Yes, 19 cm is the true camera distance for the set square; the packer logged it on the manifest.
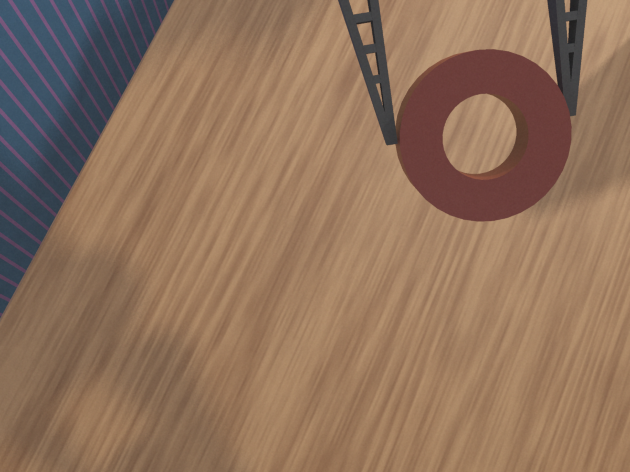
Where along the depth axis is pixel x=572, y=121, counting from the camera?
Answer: 50.6 cm
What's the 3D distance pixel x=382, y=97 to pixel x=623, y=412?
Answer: 26.1 cm
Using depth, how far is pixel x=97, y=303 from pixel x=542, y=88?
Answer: 28.8 cm
